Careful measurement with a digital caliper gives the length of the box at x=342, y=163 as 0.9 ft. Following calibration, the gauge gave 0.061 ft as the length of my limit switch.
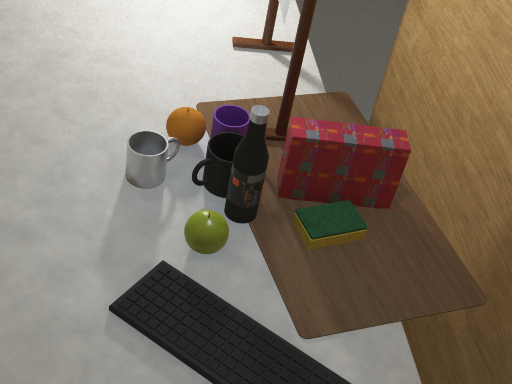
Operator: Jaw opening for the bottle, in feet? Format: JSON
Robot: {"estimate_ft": 0.2}
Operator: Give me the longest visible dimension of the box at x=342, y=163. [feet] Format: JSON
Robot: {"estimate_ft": 0.9}
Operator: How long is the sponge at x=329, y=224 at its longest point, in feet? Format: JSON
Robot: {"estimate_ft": 0.5}
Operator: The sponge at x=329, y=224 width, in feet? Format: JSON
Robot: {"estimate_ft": 0.3}
